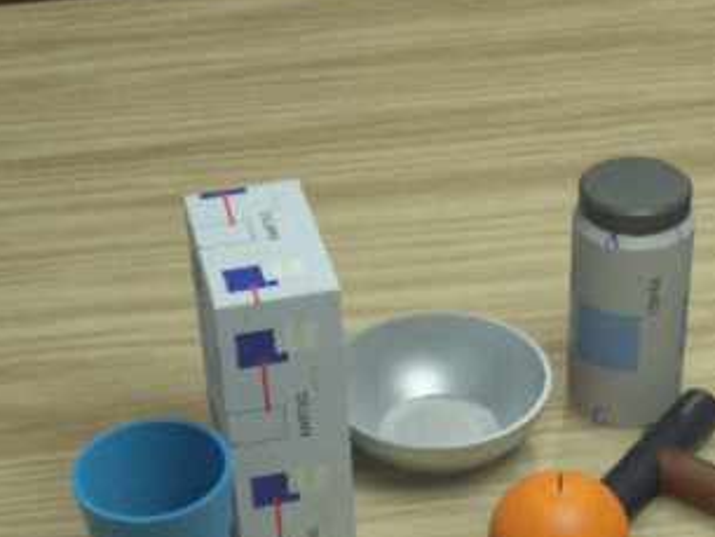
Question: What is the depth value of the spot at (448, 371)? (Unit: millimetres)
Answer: 972 millimetres.

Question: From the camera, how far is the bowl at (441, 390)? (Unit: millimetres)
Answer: 969 millimetres.

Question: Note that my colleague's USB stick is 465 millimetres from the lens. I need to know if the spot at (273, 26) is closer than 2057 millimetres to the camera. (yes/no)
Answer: Yes.

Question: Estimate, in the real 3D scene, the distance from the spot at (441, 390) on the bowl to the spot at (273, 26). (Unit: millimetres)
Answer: 490 millimetres.

